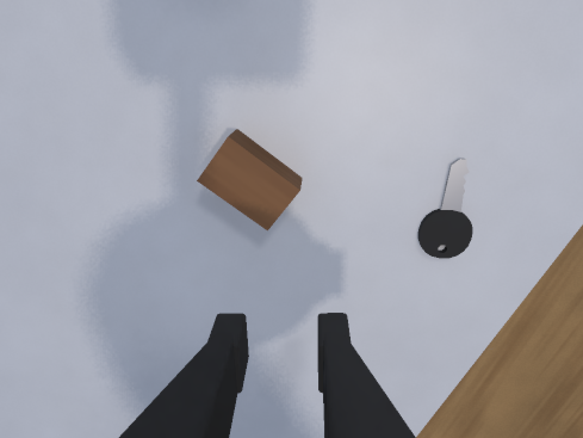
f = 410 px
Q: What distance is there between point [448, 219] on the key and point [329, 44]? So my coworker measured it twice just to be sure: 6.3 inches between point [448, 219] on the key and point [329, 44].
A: 6.3 inches.
